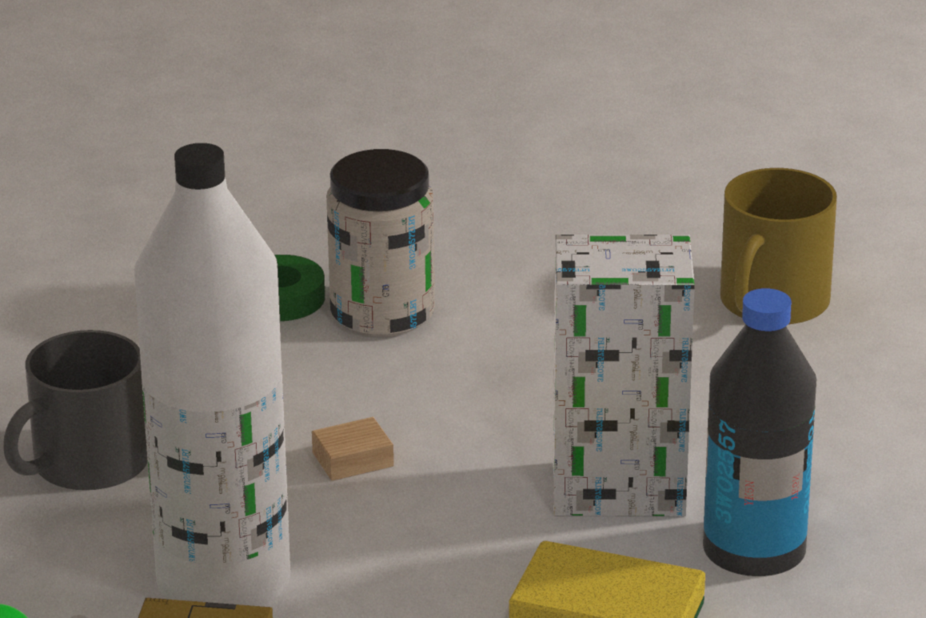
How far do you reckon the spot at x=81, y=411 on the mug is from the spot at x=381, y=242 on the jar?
0.28 m
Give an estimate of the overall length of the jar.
0.14 m
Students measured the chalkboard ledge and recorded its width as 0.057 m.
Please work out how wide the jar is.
0.08 m
